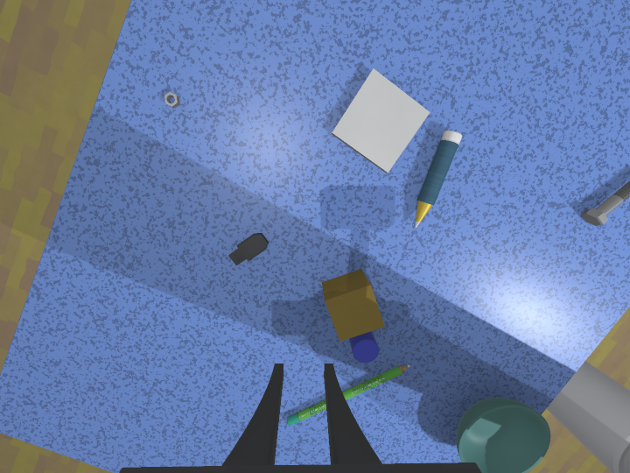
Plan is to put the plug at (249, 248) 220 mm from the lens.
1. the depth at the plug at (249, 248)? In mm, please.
Around 254 mm
